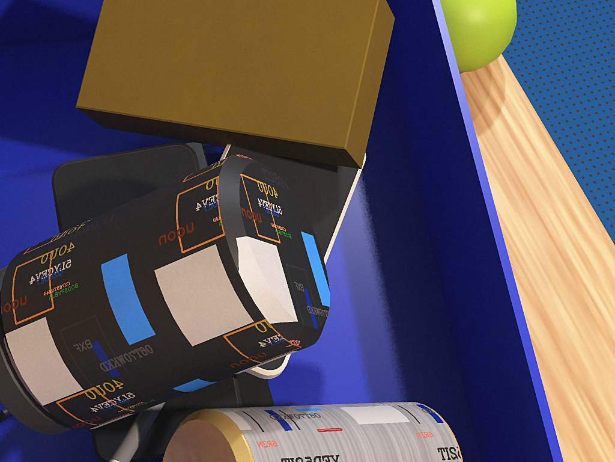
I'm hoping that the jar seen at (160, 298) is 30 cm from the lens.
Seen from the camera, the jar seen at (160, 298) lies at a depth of 49.7 cm.
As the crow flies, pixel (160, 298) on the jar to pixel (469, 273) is 21.5 cm.
